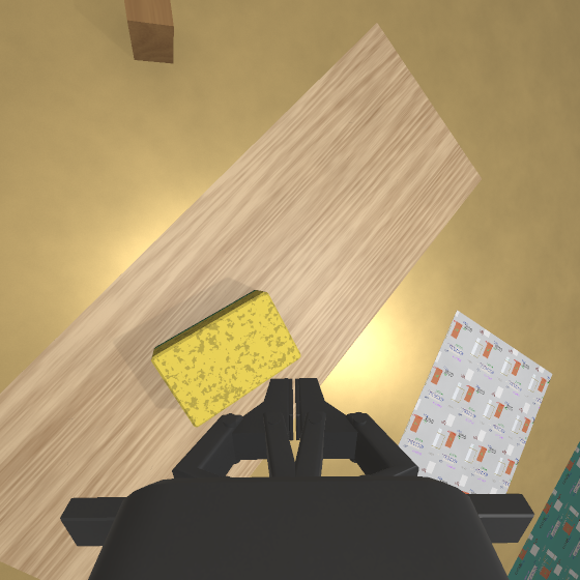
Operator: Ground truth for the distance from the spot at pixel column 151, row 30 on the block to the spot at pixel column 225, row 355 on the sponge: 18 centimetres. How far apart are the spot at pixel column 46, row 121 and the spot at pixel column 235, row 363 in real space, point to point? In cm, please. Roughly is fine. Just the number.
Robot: 17
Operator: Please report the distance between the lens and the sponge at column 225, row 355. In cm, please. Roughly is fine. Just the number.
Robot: 19
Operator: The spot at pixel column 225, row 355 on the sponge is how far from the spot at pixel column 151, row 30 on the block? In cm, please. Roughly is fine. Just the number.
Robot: 18
